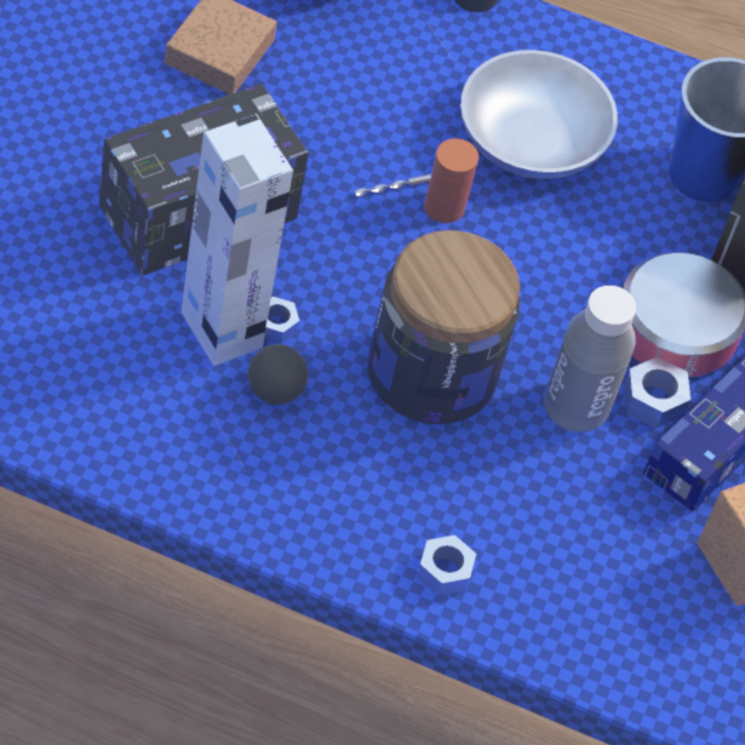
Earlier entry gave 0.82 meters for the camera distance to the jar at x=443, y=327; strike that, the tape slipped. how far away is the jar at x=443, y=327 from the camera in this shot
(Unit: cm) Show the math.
True size ≈ 8.5 cm
Opposite edges: (379, 307), (508, 347)
Size in pixels = √((508 - 379)² + (347 - 307)²) = 135 px
Focal length ≈ 2670 px
Distance = focal length × true size / size in pixels = 2670 × 8.5 / 135 = 168.1 cm
